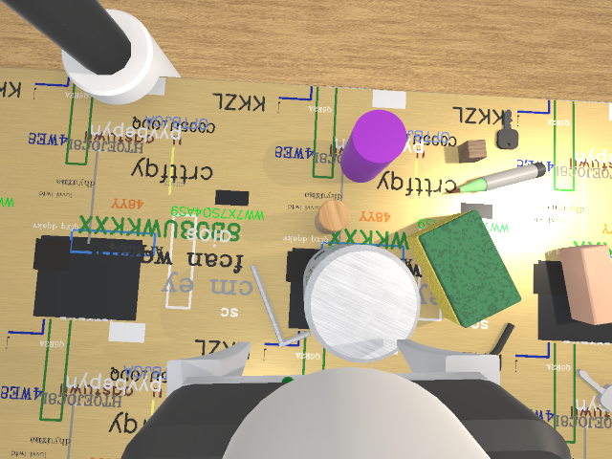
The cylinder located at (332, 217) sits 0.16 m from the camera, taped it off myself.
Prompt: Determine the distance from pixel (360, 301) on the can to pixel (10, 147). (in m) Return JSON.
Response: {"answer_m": 0.279}

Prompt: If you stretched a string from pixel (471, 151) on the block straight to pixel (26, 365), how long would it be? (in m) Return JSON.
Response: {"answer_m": 0.36}

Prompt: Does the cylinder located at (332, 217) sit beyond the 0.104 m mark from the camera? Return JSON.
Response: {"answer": true}

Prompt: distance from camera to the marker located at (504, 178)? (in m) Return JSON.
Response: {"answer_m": 0.198}

